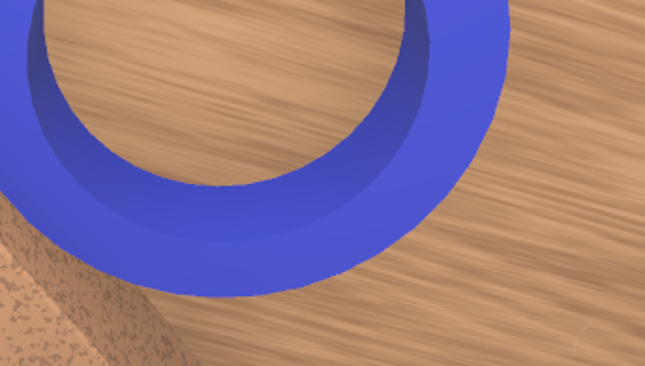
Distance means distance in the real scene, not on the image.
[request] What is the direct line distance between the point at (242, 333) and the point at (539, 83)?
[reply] 3.6 inches
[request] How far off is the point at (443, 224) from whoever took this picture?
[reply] 9.2 inches
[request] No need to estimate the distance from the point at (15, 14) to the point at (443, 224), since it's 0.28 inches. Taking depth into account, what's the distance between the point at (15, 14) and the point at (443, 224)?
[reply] Roughly 4.4 inches. The 0.28 inches figure must have the wrong number or unit.
